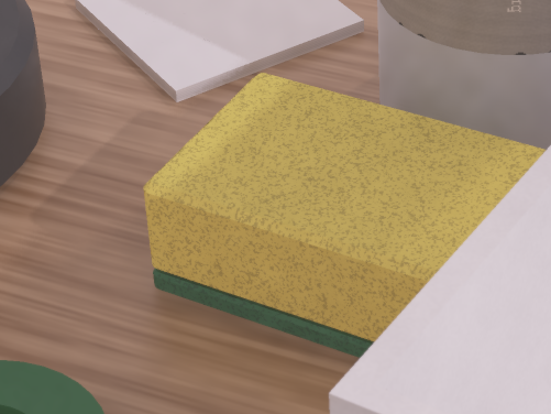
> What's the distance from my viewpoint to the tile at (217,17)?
about 614 millimeters
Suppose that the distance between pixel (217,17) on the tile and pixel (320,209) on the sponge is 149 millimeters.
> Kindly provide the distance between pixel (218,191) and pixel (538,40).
about 98 millimeters
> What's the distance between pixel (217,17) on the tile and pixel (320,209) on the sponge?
149 millimeters
